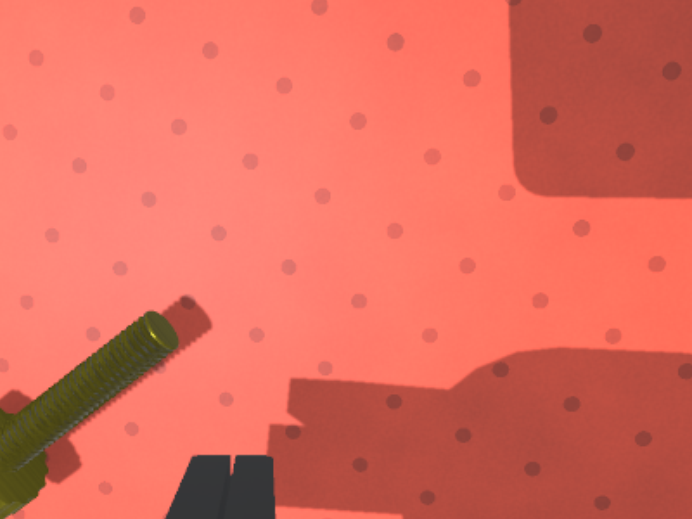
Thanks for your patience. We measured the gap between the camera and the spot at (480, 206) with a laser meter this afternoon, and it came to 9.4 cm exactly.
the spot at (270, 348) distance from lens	9.8 cm.
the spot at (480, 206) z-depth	9.4 cm.
